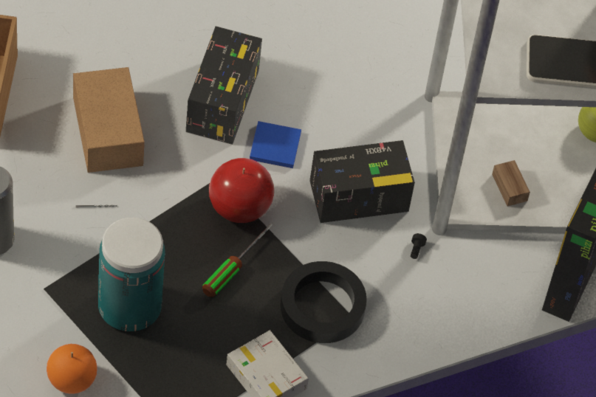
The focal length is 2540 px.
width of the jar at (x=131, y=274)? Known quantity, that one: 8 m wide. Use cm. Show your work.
8 m can't be right, so I'll go by the picture.
Distance from the camera ~ 308.7 cm
Edge pixels: (99, 273), (163, 275)
Apparent size = sqrt((163 - 99)**2 + (275 - 273)**2) = 64 px
True size = distance from the camera * apparent size / focal length = 308.7 * 64 / 2540 = 7.8 cm
